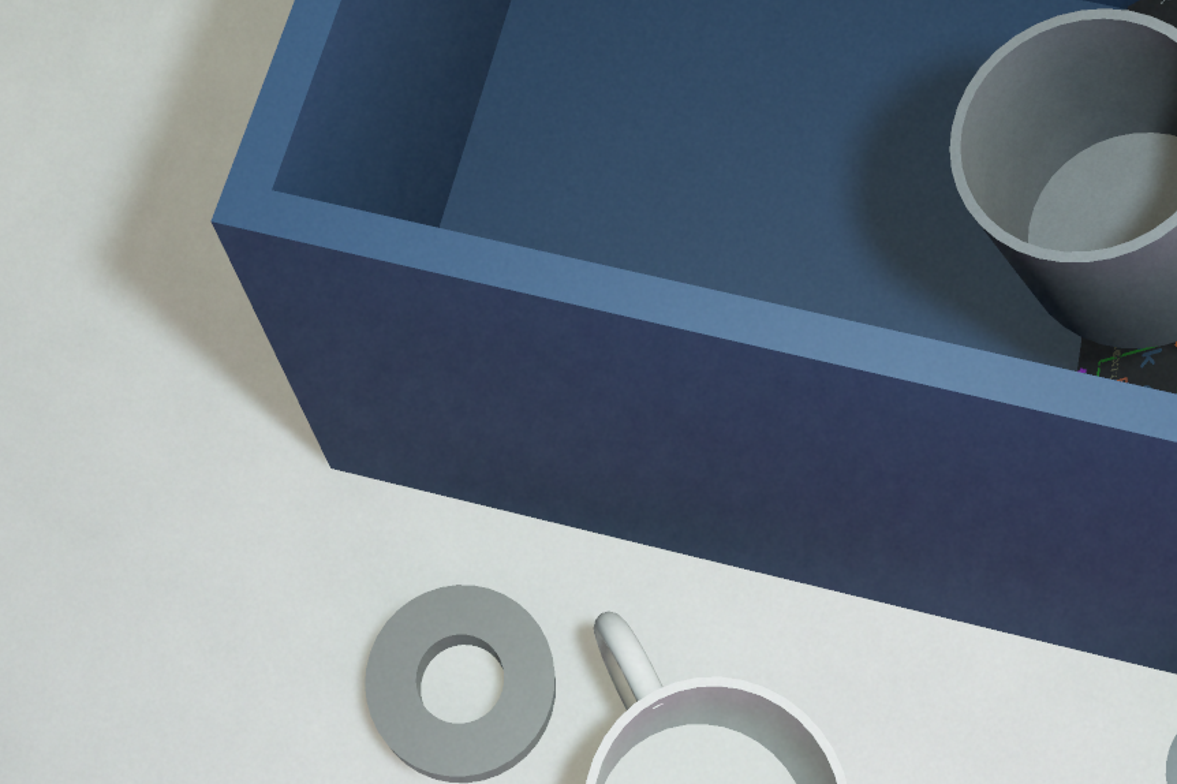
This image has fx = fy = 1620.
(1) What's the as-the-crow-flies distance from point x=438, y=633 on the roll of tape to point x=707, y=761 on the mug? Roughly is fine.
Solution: approximately 11 centimeters
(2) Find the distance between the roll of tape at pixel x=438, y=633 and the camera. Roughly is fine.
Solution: approximately 59 centimeters
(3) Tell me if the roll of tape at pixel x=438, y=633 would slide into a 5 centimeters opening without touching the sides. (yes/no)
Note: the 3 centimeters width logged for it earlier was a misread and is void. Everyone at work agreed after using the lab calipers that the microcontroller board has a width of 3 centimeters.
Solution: no
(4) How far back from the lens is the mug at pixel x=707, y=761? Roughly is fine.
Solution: approximately 59 centimeters
